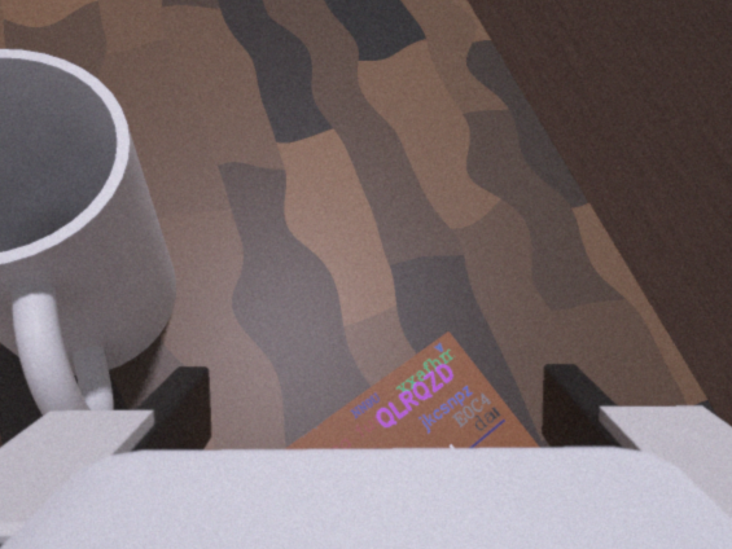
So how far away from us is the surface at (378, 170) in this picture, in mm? 286
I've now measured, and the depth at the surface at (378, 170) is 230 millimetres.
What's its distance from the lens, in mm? 230
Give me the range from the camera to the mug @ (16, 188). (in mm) 171
